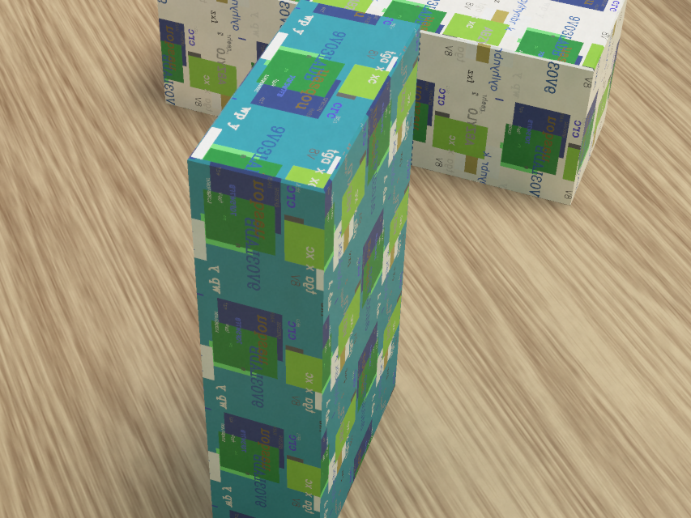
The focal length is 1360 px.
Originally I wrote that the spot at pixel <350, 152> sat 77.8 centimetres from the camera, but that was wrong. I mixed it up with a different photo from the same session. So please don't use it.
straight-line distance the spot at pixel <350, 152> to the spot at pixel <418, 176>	25.5 centimetres
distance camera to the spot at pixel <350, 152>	37.2 centimetres
